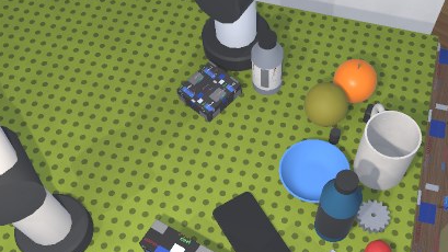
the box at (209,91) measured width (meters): 0.087
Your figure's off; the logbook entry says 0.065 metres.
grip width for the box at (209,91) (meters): 0.065
